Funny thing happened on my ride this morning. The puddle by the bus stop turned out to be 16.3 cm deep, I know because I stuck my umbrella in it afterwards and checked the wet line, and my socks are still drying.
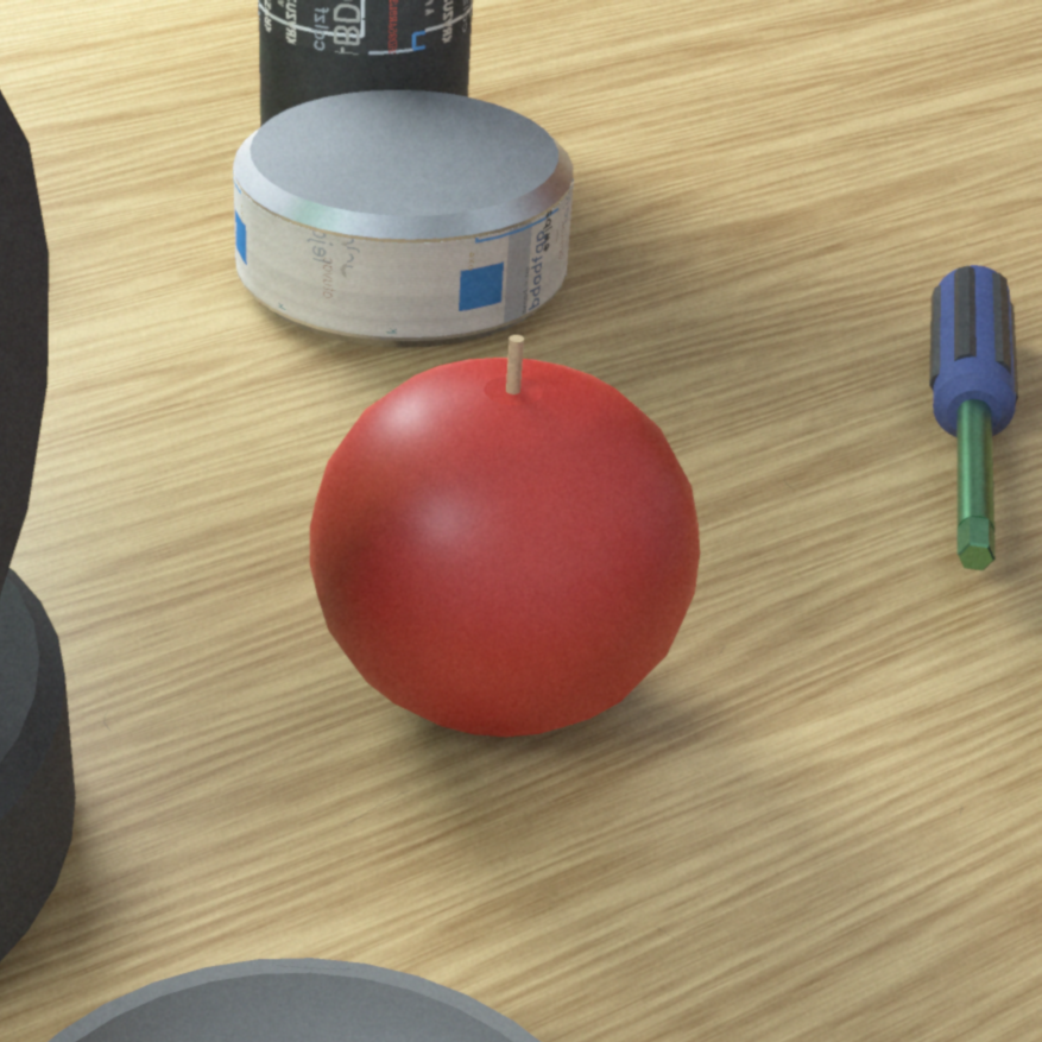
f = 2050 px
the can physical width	8.2 cm
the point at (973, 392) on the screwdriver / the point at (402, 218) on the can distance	13.5 cm
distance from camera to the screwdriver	45.4 cm
